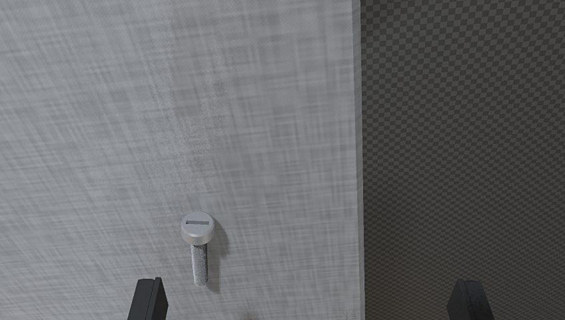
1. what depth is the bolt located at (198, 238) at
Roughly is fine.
14 cm
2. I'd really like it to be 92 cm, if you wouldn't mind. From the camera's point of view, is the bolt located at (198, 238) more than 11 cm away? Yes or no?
yes
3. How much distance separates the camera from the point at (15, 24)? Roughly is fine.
10 cm
